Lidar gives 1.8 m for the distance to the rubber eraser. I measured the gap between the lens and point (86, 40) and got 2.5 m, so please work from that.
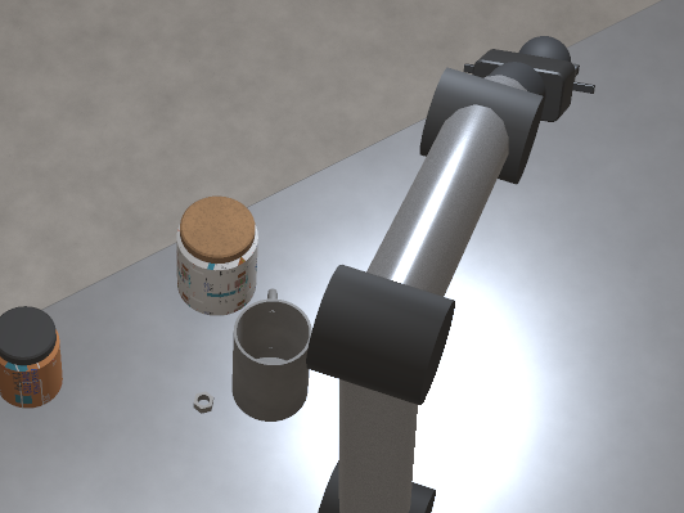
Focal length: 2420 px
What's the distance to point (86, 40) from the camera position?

2.5 m.

